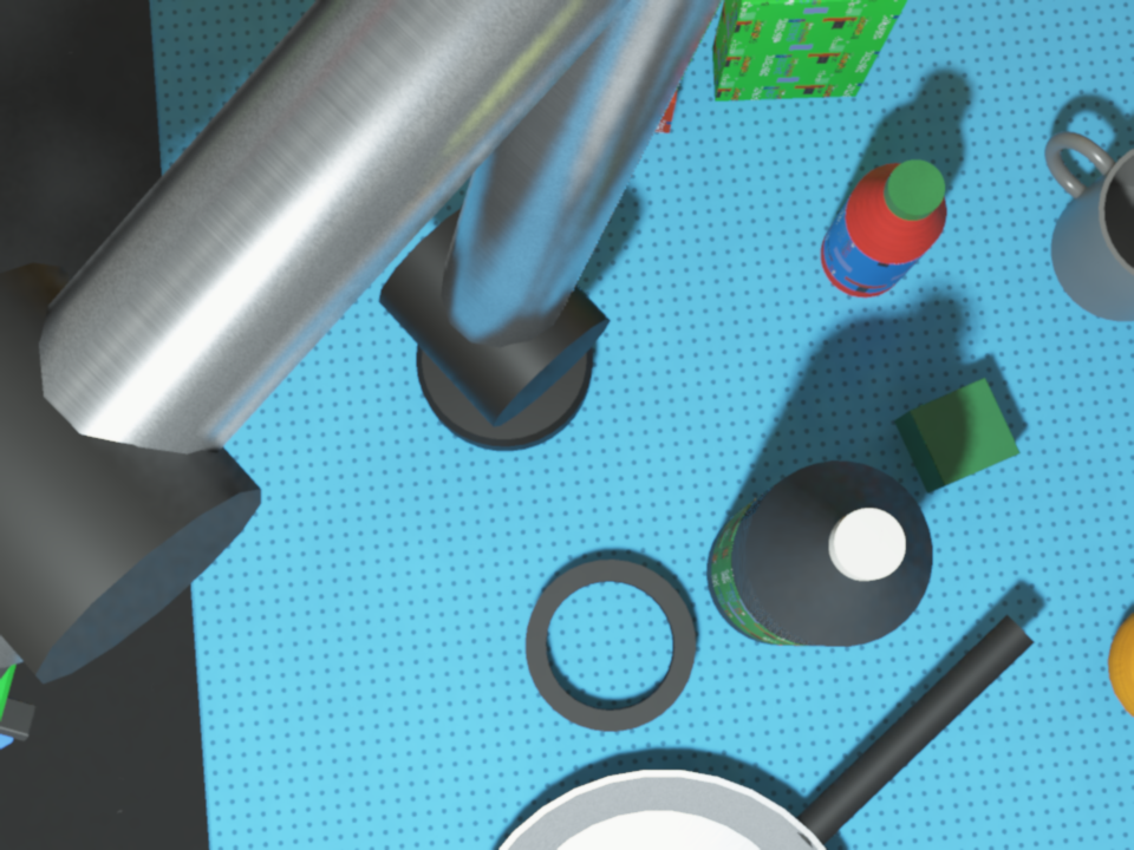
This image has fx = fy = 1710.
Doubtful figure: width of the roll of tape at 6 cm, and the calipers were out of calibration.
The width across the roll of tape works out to 10 cm.
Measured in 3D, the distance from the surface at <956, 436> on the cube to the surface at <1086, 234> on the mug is 14 cm.
